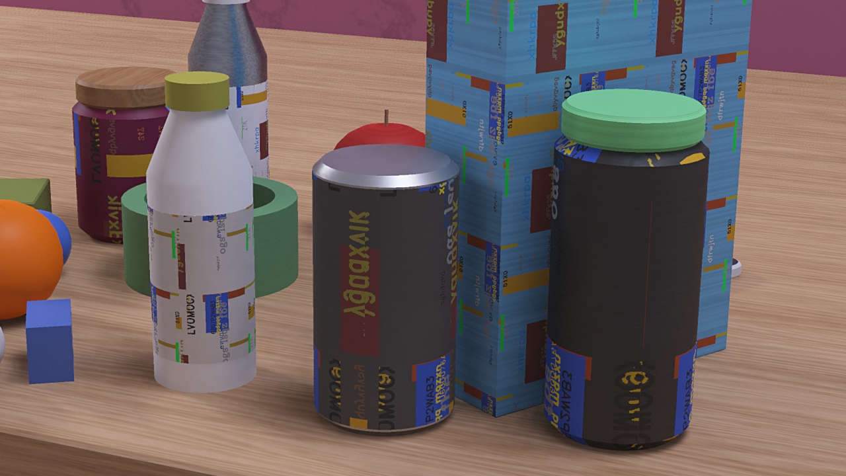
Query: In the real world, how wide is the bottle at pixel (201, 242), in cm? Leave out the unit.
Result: 5
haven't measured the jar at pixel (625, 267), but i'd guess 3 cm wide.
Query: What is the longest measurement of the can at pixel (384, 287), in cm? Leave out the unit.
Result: 13
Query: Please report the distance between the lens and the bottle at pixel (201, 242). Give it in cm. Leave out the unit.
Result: 73
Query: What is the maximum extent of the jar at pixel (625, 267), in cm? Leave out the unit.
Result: 16
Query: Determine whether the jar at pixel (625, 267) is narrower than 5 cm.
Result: no
